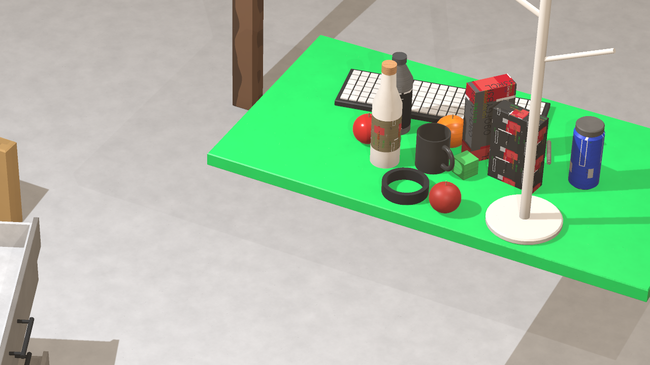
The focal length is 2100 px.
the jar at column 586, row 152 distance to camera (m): 4.12
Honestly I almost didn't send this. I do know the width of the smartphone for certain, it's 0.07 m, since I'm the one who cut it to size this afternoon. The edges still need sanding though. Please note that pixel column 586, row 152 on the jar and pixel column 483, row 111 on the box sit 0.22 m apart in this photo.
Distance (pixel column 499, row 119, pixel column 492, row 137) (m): 0.05
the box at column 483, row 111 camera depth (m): 4.13
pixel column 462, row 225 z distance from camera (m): 4.03
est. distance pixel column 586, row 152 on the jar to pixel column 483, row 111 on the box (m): 0.22
